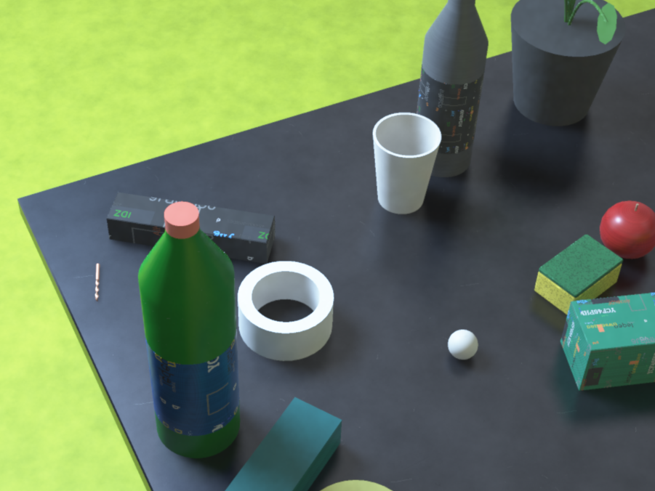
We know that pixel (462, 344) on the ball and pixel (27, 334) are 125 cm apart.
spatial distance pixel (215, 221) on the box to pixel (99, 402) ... 95 cm.
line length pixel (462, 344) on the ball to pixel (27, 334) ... 125 cm.
